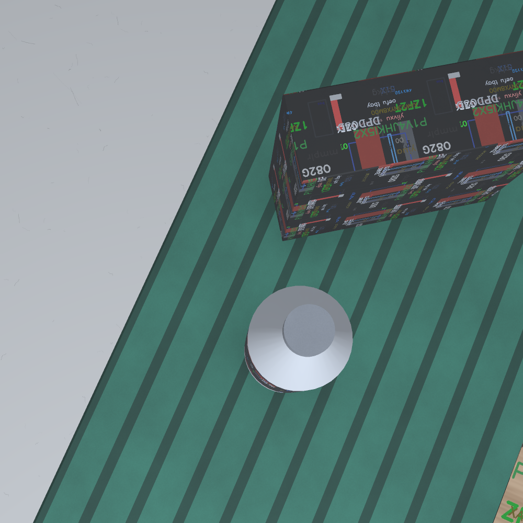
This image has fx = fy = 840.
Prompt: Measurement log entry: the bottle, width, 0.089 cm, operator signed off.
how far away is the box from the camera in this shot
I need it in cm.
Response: approximately 51.8 cm

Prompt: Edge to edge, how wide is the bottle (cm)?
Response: 0.089 cm can't be right. It looks like about 6.9 cm.

